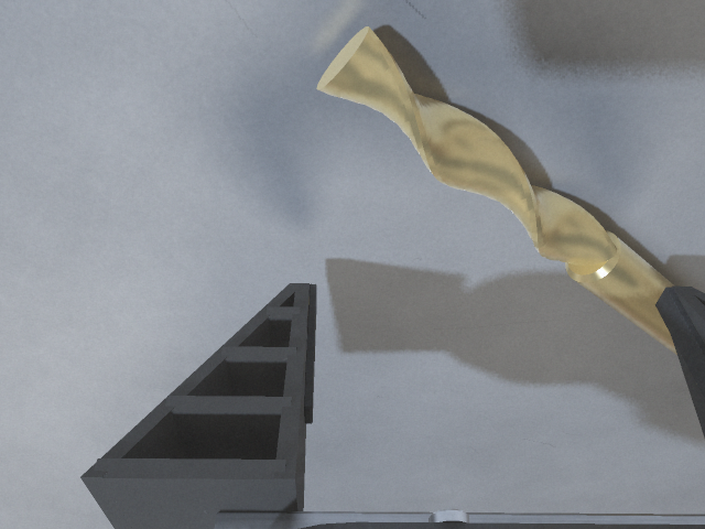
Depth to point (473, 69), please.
0.095 m
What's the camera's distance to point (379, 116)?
0.1 m
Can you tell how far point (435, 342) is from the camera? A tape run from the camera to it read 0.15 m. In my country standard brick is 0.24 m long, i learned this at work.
0.15 m
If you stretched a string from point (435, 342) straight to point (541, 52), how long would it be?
0.079 m
